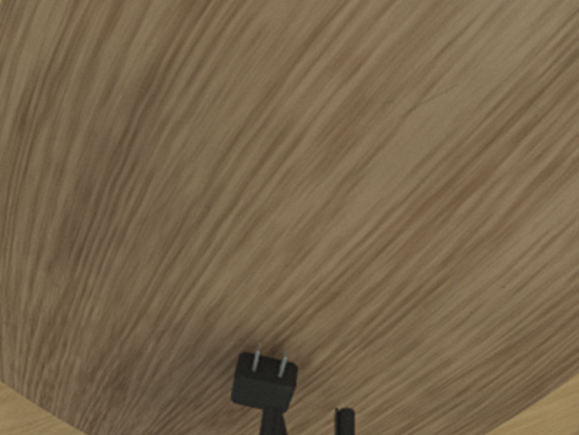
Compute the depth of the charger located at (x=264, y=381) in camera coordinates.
18 centimetres.
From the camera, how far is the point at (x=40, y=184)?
16 centimetres.
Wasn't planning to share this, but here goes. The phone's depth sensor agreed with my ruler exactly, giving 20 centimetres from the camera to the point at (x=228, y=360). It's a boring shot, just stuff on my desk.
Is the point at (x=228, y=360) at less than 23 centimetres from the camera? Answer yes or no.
Yes.
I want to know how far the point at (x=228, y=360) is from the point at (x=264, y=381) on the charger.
3 centimetres.
